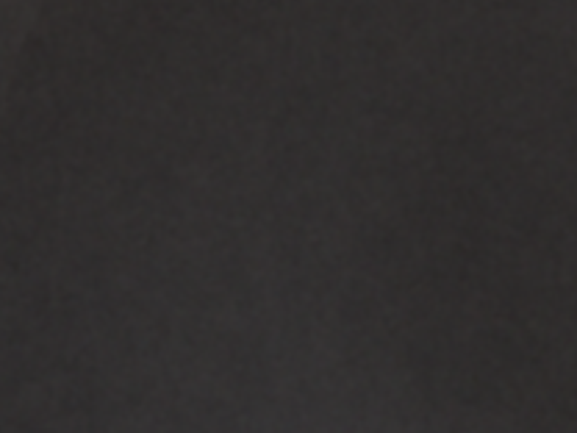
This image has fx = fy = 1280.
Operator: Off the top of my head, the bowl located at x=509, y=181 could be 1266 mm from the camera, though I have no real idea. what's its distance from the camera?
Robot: Around 123 mm.
